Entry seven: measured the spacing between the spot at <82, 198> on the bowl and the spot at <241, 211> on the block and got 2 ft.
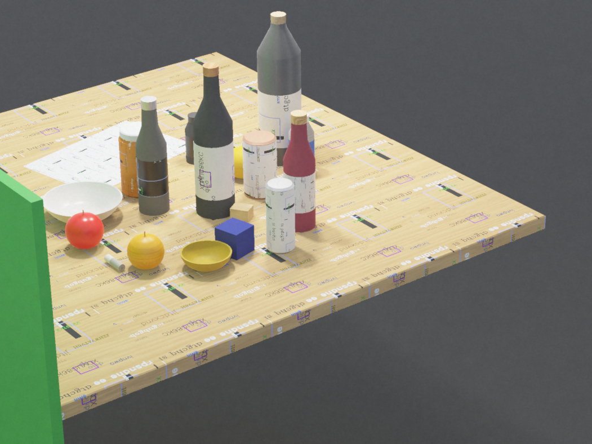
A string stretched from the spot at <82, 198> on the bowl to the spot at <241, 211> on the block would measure 2 ft.
